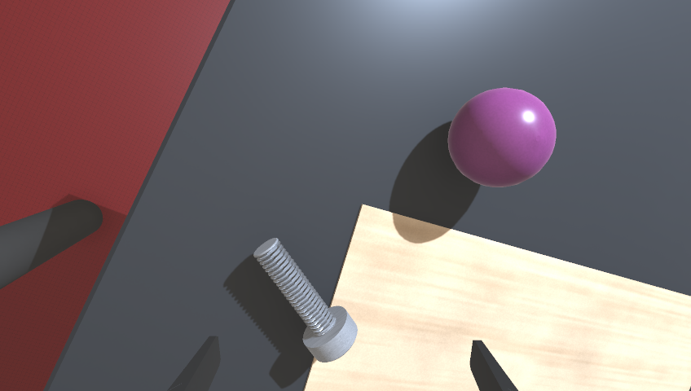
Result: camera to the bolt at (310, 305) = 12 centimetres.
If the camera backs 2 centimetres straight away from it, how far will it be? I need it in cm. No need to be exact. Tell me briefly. Going by the figure you gave, it's 14 centimetres.
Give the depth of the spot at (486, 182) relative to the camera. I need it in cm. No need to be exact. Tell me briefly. The distance between the lens and the spot at (486, 182) is 12 centimetres.
